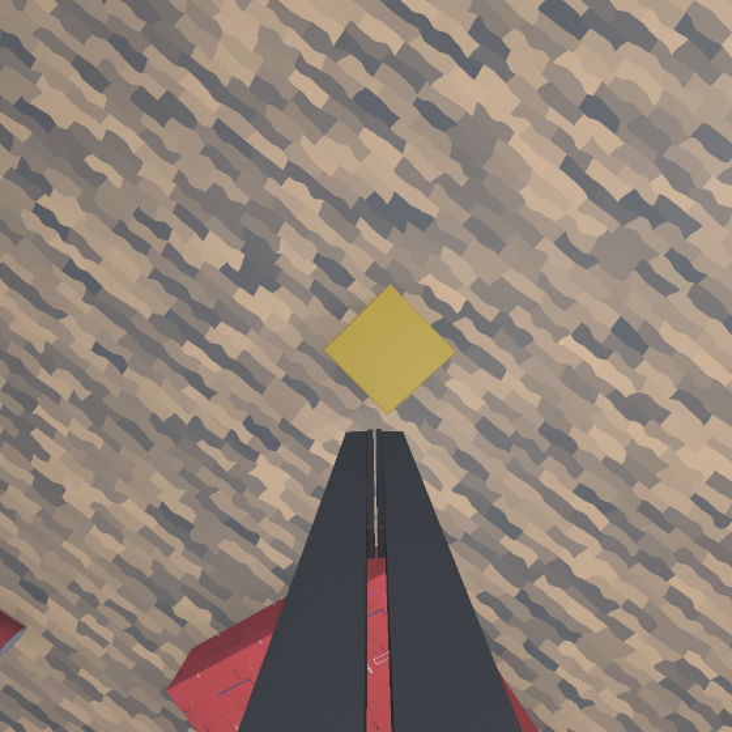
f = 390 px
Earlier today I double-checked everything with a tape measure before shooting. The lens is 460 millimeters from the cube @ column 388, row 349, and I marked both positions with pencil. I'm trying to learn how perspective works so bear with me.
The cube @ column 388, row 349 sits 460 millimeters from the camera.
